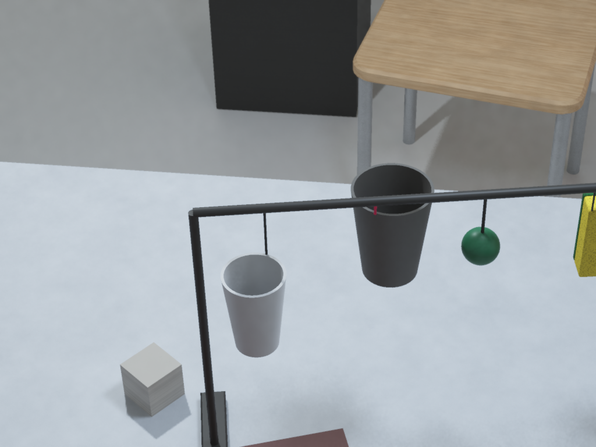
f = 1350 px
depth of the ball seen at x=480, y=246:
1.4 meters
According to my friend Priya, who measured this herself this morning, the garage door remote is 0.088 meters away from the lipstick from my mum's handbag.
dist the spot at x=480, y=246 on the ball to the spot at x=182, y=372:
0.4 meters
